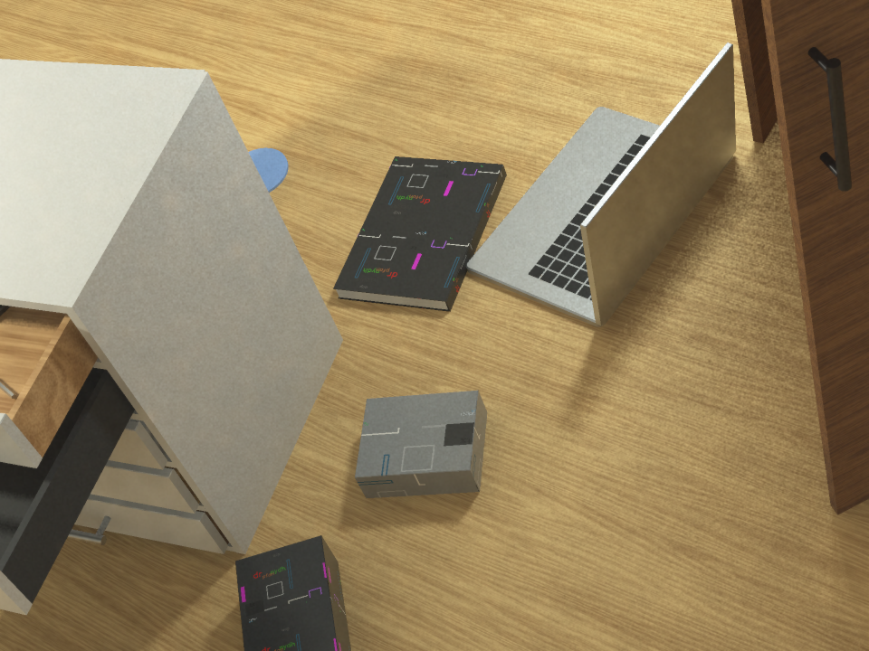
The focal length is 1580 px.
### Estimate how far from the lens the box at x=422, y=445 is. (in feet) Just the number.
6

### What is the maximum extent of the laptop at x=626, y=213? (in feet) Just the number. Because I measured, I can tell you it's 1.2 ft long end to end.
1.2

